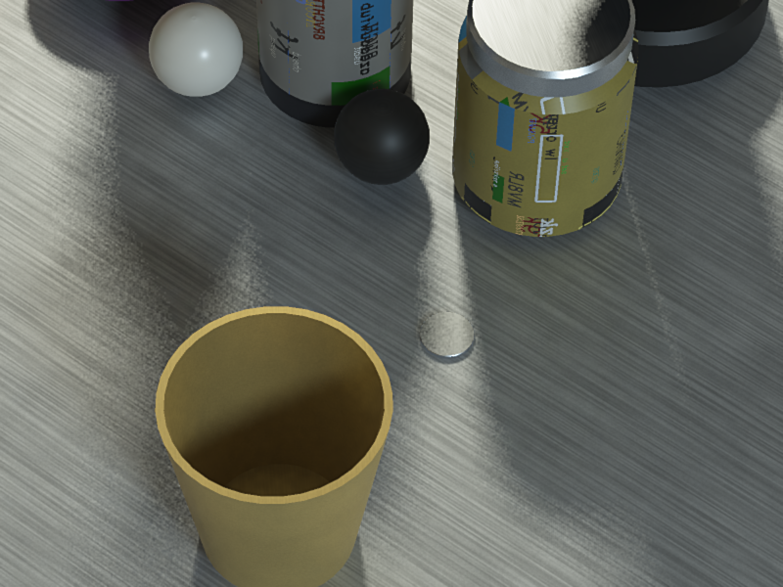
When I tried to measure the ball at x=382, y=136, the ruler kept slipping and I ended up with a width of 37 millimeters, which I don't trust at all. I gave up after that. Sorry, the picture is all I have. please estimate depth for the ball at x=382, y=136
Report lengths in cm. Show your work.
Actual span ≈ 3.9 cm
Edge pixels: (334, 136), (429, 136)
Span in the image = 429 − 334 = 95 px
Focal length ≈ 2790 px
Depth = focal length × actual span / span in the image = 2790 × 3.9 / 95 = 114.5 cm
